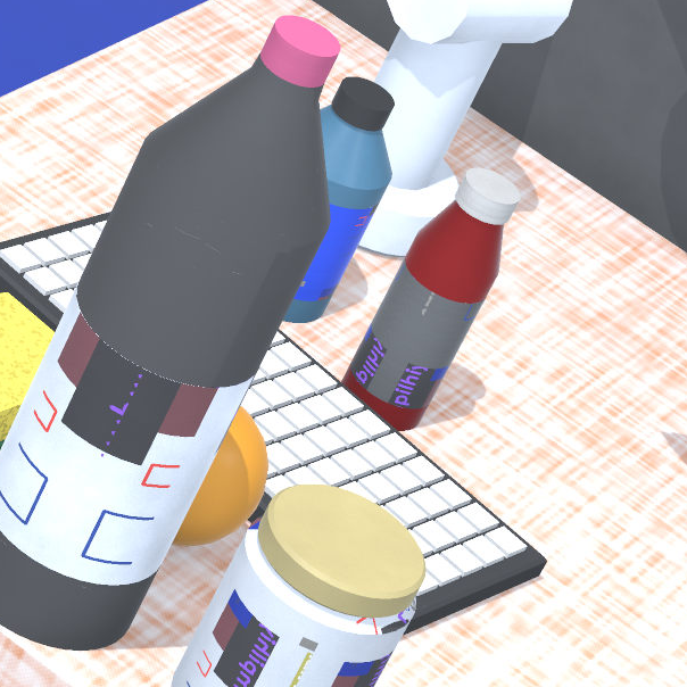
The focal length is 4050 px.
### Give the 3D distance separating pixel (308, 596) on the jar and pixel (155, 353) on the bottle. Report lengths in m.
Looks like 0.13 m.

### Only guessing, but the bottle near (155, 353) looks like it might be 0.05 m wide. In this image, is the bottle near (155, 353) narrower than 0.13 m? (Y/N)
Y.

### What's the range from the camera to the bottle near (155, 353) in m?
It's about 1.74 m away.

